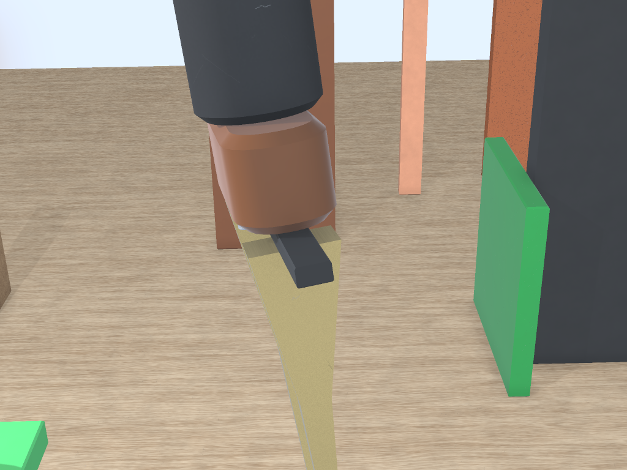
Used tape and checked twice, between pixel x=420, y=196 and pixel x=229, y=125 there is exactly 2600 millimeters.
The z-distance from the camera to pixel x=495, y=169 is 1904 millimeters.
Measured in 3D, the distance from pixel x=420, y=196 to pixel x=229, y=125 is 2600 millimeters.
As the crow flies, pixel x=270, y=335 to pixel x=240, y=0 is 1870 millimeters.
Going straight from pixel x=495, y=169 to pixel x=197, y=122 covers 1860 millimeters.
